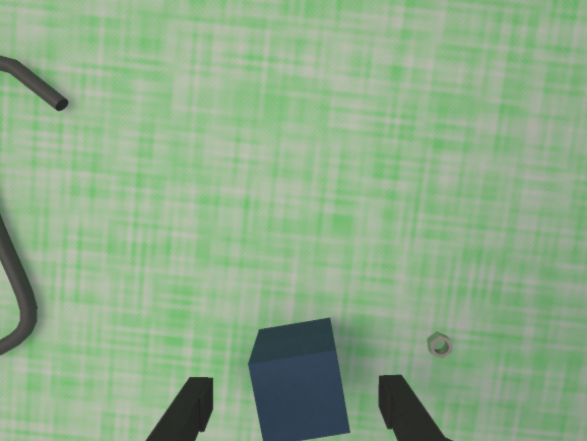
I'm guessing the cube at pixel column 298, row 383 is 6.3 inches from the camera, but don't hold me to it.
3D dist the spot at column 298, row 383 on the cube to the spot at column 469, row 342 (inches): 3.4
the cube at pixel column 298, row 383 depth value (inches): 5.6
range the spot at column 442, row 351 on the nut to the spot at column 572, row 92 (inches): 5.1
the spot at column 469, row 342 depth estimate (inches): 6.8
